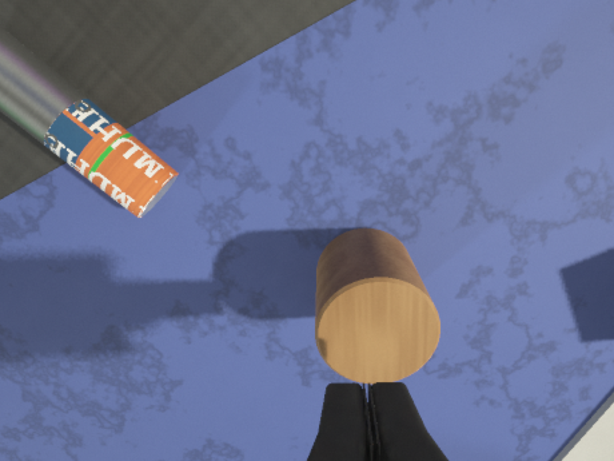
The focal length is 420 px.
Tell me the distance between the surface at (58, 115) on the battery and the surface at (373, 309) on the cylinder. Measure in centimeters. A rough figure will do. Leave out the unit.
11
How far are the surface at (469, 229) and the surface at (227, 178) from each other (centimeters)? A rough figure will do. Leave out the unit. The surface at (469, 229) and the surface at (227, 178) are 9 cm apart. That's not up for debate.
9
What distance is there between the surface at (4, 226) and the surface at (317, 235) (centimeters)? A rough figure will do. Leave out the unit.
12
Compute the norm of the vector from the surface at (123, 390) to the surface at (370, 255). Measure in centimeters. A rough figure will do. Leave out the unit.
13
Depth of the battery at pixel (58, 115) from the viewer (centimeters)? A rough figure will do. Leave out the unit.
13
